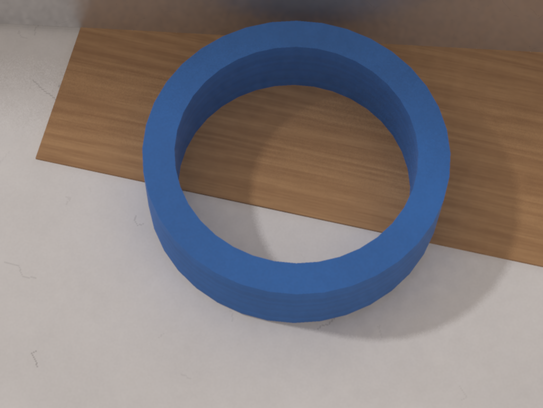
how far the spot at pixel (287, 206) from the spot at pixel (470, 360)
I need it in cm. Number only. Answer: 7.7
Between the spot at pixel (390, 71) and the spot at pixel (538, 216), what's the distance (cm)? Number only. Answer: 6.8
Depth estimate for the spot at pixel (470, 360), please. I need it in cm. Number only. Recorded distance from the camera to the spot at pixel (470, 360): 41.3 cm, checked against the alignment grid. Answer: 41.3
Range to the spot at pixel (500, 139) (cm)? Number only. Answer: 44.6
